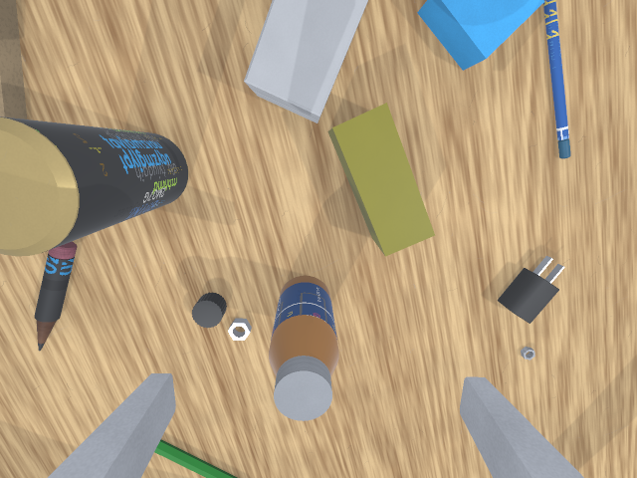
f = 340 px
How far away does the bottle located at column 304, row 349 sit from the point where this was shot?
7.4 inches
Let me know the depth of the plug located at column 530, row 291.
10.4 inches
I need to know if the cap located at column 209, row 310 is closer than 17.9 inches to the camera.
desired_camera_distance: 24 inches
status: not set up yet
Yes
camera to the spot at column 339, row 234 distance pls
10.7 inches
